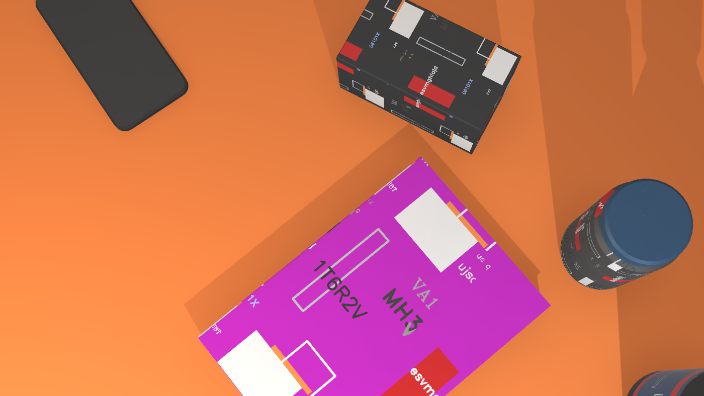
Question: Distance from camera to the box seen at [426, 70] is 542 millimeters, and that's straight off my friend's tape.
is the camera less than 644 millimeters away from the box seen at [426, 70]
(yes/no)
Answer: yes

